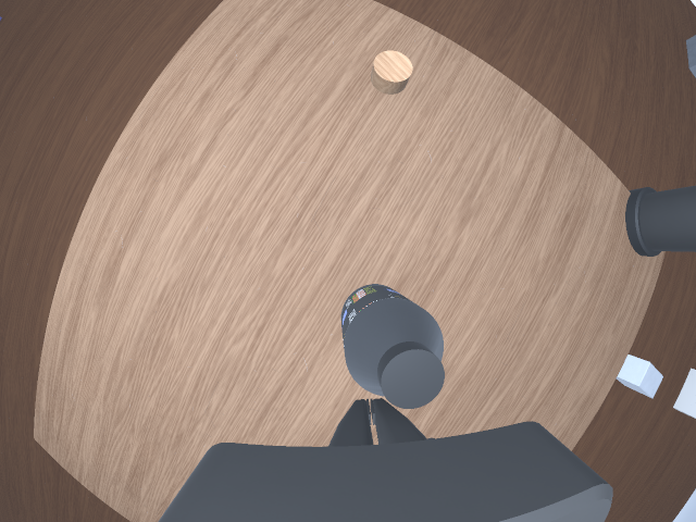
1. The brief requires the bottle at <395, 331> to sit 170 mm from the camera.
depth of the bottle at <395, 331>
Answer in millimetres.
158 mm.
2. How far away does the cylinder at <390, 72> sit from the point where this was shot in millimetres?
248 mm.
